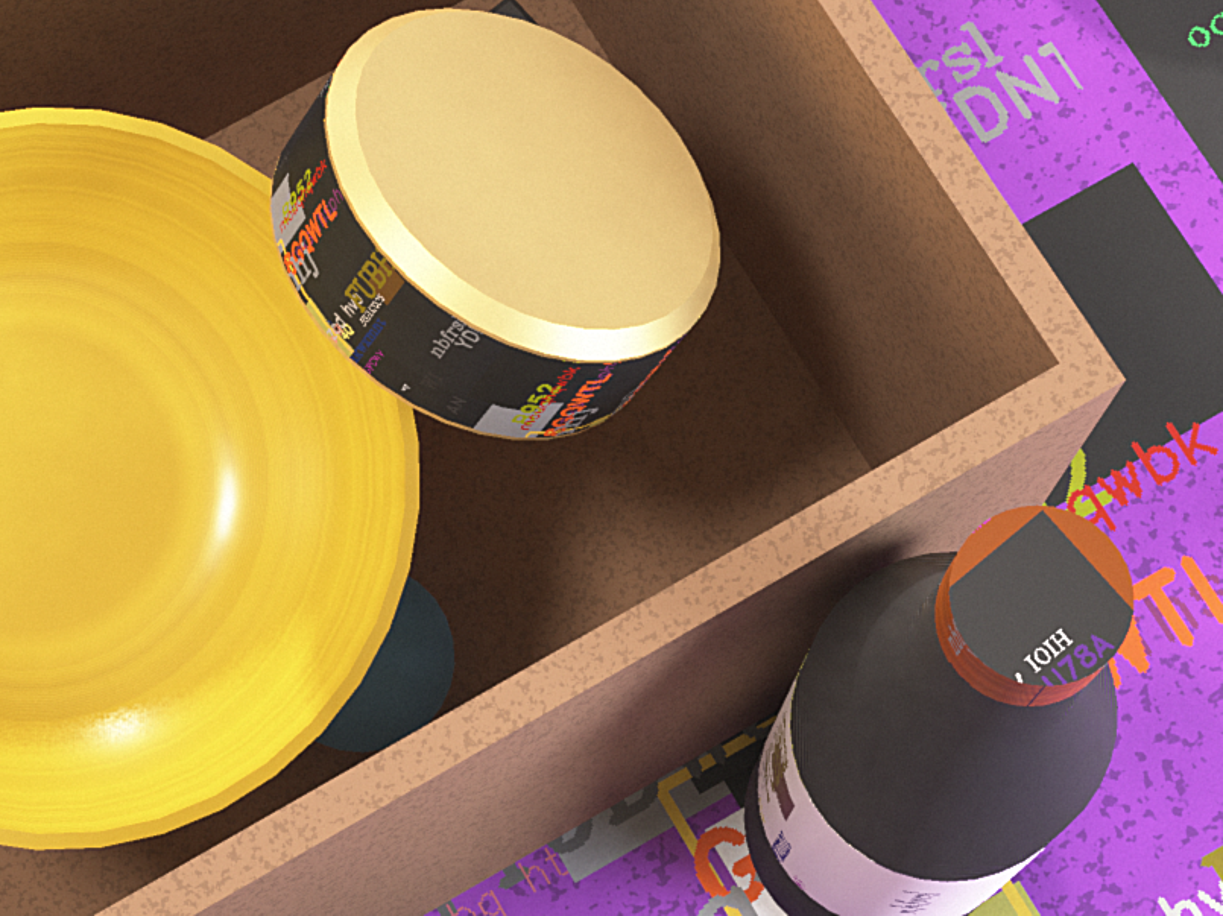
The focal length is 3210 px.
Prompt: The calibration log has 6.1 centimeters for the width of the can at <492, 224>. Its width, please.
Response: 6.1 centimeters wide.

